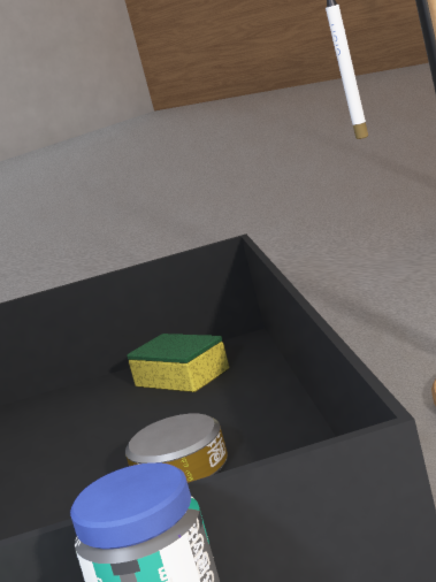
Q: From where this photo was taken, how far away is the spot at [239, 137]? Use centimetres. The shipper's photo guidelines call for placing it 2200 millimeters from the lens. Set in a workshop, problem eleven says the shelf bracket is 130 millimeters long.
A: 306.1
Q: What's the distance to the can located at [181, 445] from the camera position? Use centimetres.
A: 82.4
